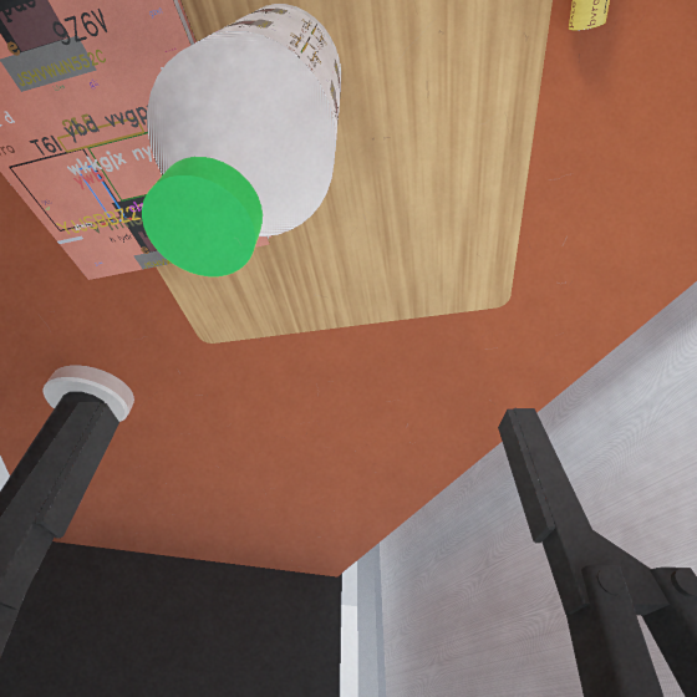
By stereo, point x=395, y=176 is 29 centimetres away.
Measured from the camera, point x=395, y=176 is 29 centimetres away.
